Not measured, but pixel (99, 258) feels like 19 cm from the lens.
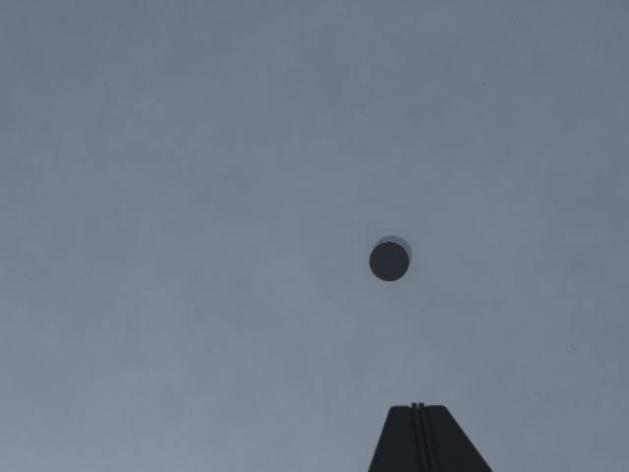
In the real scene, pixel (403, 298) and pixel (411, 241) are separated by 3 cm, point to point.
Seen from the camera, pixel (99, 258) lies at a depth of 30 cm.
